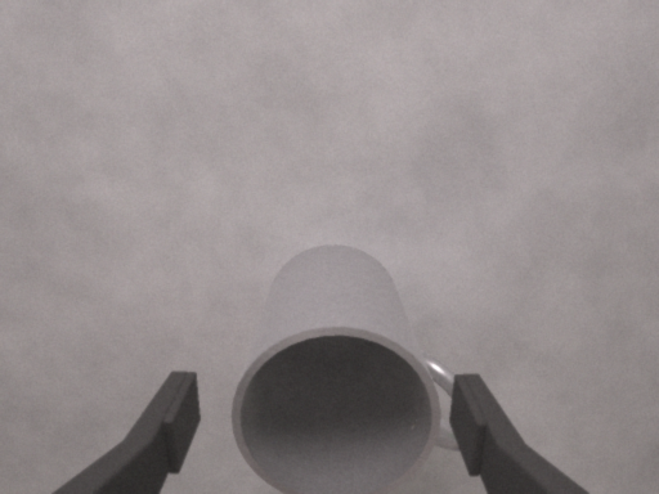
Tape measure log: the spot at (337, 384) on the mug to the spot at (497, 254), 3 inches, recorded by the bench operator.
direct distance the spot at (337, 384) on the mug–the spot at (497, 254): 3 inches.
